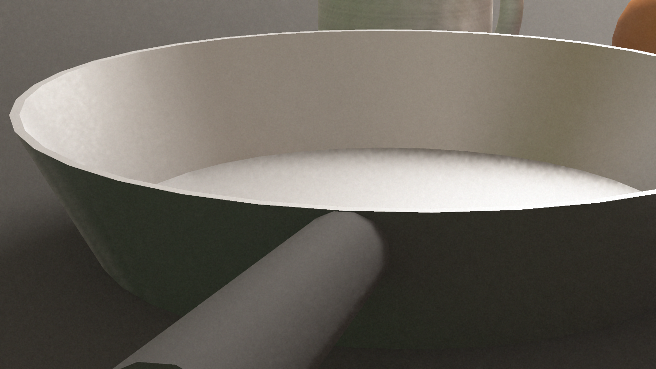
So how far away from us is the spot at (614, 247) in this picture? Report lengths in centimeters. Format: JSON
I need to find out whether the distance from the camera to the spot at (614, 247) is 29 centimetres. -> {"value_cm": 36.9}
